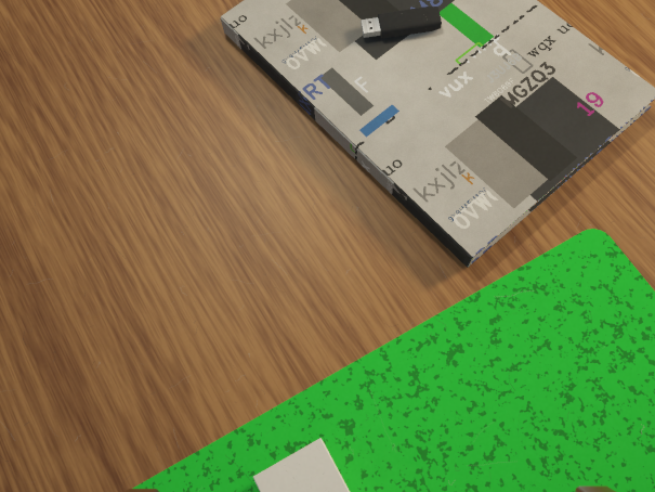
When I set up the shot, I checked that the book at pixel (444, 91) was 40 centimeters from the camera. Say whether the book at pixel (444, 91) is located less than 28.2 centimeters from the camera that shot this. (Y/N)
N

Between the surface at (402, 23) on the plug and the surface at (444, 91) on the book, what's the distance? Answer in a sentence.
The distance from the surface at (402, 23) on the plug to the surface at (444, 91) on the book is 5.6 centimeters.

